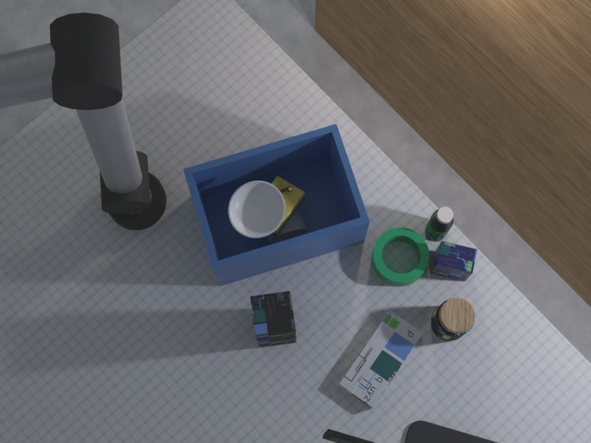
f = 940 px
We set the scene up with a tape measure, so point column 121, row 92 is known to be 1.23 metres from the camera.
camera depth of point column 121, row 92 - 1.23 metres.
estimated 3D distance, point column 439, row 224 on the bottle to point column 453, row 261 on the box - 0.07 metres.
